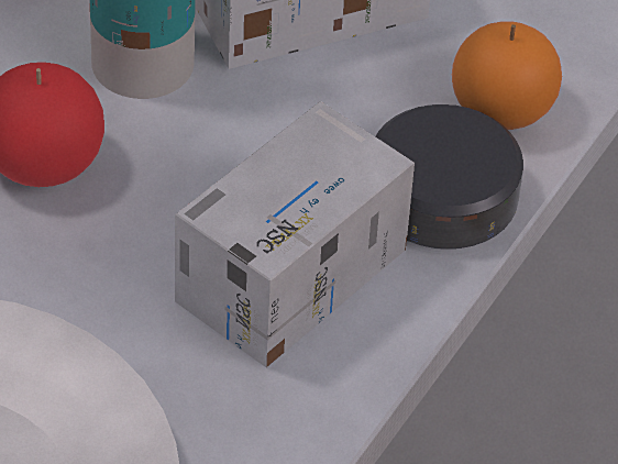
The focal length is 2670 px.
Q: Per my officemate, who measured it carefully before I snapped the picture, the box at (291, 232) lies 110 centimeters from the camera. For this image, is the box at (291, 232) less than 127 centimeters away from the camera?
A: yes
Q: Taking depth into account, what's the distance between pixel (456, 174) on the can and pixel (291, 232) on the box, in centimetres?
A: 10 centimeters
